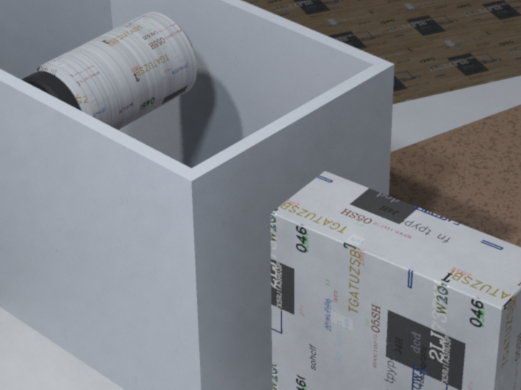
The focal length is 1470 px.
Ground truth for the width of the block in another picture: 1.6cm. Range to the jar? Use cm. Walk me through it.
True size ≈ 6.6 cm
Edges: (95, 38), (135, 119)
Size in the image = √((135 - 95)² + (119 - 38)²) = 90 px
Depth = focal length × true size / size in the image = 1470 × 6.6 / 90 = 107.8 cm
